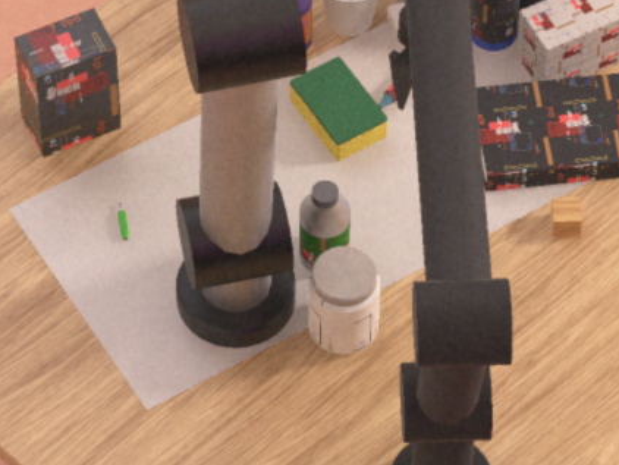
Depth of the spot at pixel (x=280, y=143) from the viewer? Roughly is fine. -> ~4.7 m.
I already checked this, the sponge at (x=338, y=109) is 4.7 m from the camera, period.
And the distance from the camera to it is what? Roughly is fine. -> 4.7 m.
